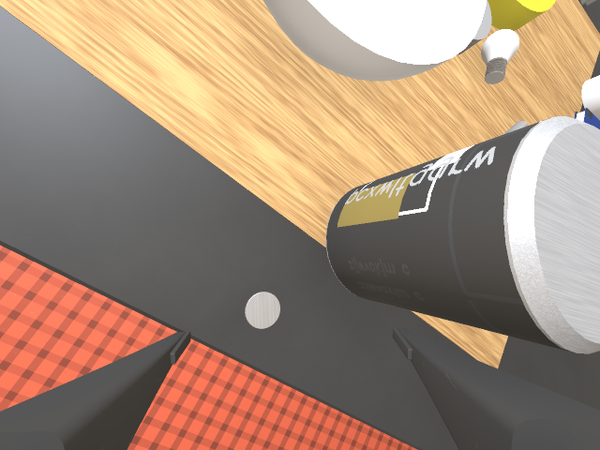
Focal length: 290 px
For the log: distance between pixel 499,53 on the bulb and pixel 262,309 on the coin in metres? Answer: 0.264
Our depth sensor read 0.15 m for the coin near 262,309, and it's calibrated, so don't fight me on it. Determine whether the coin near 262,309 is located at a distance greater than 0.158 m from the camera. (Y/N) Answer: N
